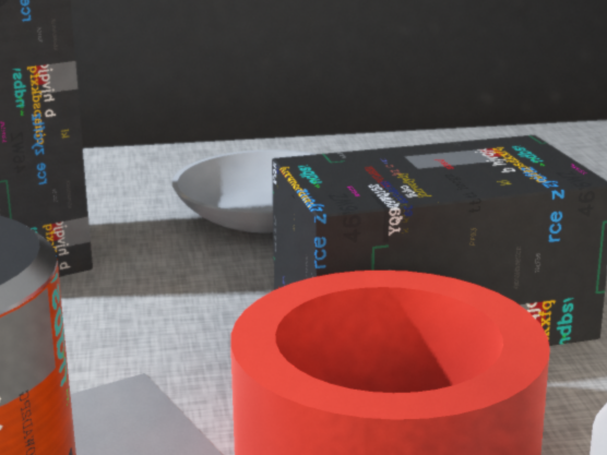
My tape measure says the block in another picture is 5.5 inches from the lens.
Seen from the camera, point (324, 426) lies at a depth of 12.9 inches.
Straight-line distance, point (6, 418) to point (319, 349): 6.3 inches.
